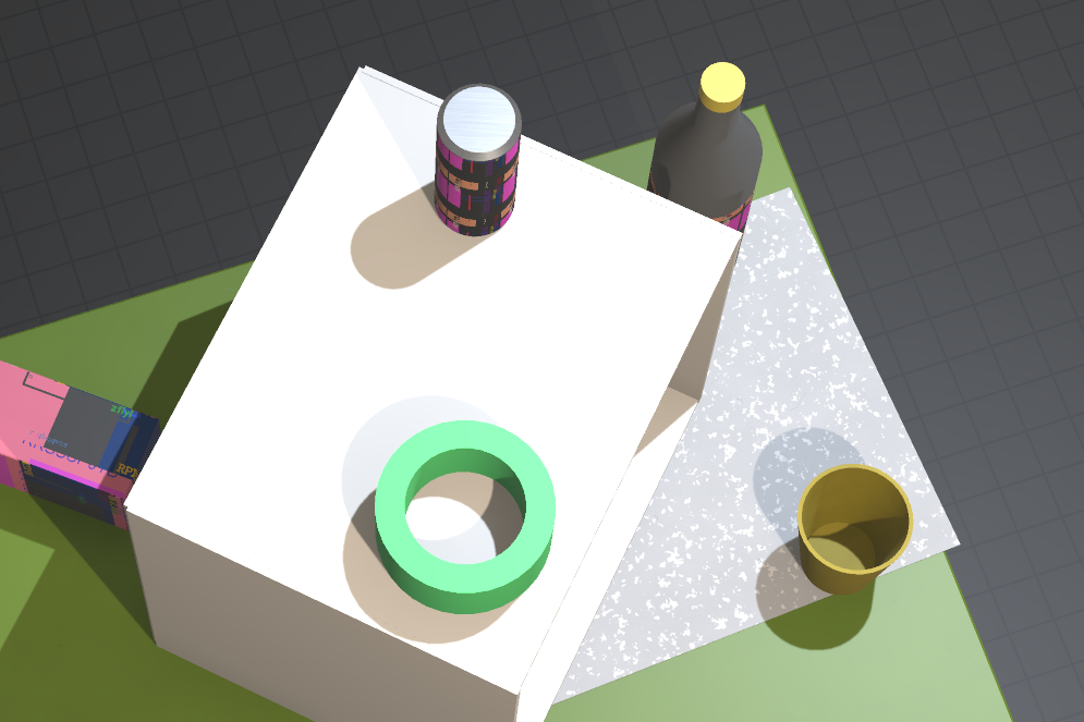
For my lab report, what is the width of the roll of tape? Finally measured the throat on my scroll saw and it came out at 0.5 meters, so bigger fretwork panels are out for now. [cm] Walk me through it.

Depth ≈ 221.8 cm
Endpoints: (375, 517), (555, 517)
Size in pixels = 555 − 375 = 180 px
Focal length ≈ 3560 px
Actual size = depth × size in pixels / focal length = 221.8 × 180 / 3560 = 11.2 cm
